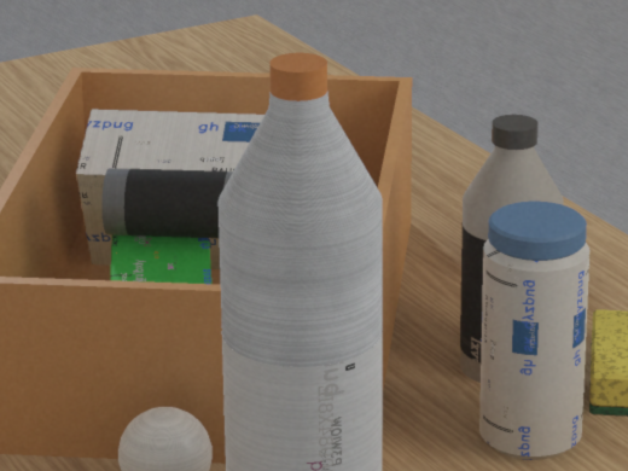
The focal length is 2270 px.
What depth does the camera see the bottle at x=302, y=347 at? 1.201 metres
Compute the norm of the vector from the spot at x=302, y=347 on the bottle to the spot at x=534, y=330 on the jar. 0.225 metres
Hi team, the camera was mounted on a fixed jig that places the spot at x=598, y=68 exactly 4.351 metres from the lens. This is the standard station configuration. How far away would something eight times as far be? 34.808 metres
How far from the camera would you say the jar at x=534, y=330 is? 1.378 metres
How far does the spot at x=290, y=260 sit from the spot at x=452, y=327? 0.428 metres
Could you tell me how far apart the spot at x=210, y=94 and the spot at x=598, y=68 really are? 2.711 metres
